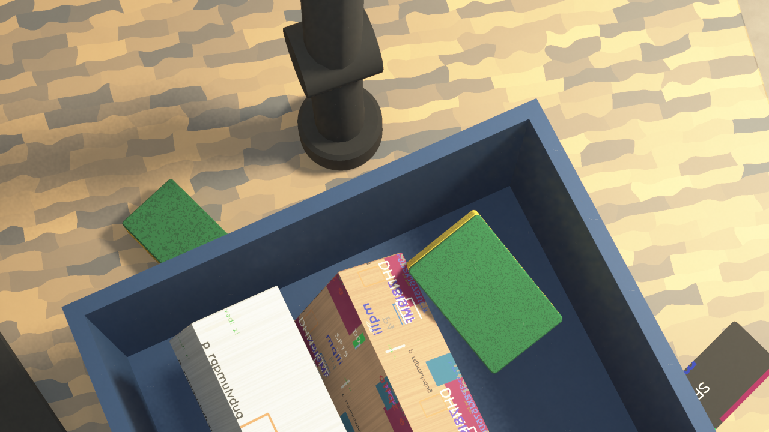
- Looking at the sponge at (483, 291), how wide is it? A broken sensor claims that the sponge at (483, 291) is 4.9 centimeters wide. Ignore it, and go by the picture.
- 6.9 centimeters
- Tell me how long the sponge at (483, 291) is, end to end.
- 11 centimeters
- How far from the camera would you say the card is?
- 112.5 centimeters
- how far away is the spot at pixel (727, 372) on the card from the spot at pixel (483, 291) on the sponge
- 27.6 centimeters
